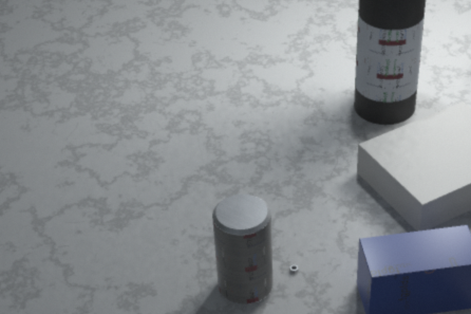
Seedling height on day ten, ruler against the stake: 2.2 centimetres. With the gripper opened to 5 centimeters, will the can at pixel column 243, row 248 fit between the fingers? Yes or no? No.
